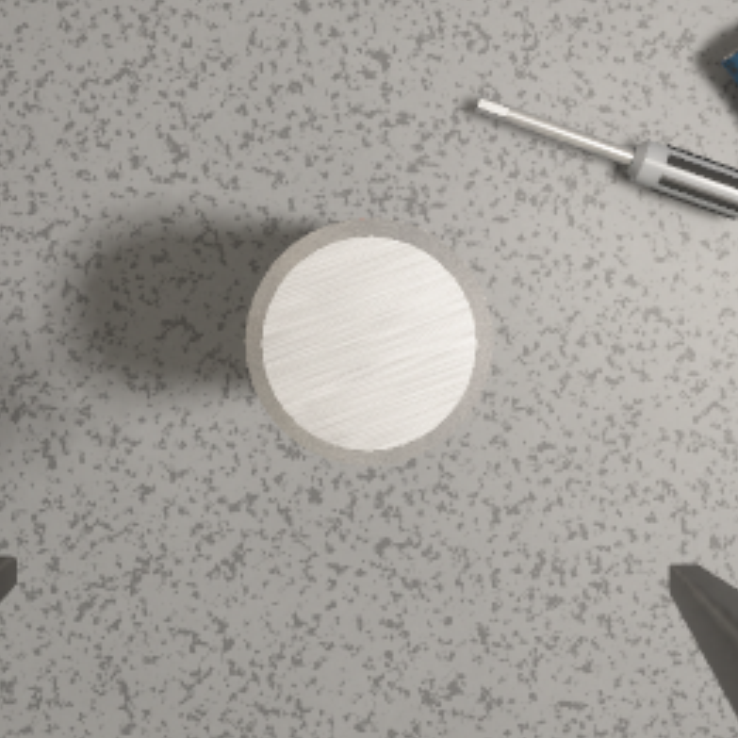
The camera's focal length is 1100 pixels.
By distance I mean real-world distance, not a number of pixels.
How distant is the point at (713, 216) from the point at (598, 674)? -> About 15.8 centimeters apart.
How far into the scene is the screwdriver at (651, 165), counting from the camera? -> The screwdriver at (651, 165) sits about 34.5 centimeters away.
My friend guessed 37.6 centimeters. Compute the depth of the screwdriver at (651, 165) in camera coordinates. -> Estimated at 34.5 centimeters.
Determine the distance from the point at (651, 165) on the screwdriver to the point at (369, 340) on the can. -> About 15.5 centimeters.
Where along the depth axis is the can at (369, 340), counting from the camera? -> It's roughly 23.3 centimeters from the lens.
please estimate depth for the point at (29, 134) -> I'd say 36.2 centimeters.
